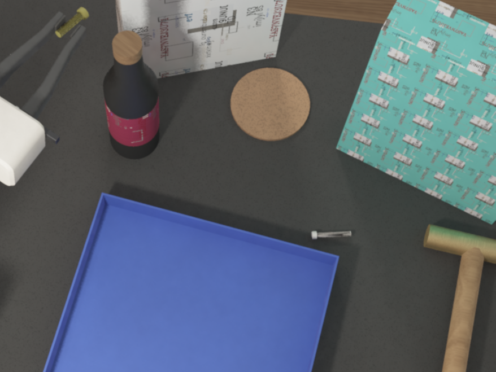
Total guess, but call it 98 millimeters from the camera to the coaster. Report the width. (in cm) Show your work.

Distance from the camera ≈ 127.3 cm
Endpoints: (230, 104), (309, 104)
Apparent span = 309 - 230 = 79 px
Focal length ≈ 1050 px
Actual span = distance from the camera · apparent span / focal length = 127.3 · 79 / 1050 = 9.6 cm
